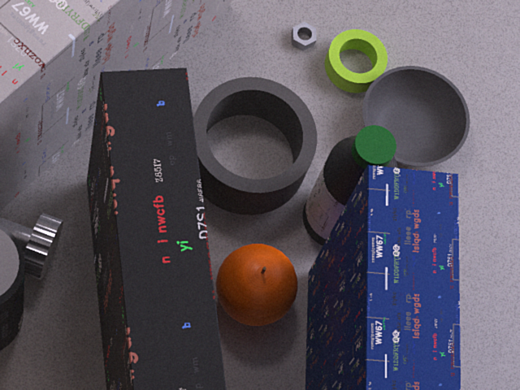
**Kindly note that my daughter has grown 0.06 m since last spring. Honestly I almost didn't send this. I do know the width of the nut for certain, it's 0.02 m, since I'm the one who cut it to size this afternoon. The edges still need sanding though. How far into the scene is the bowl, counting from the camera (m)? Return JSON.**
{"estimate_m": 1.26}

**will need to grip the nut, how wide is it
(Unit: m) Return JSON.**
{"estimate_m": 0.02}

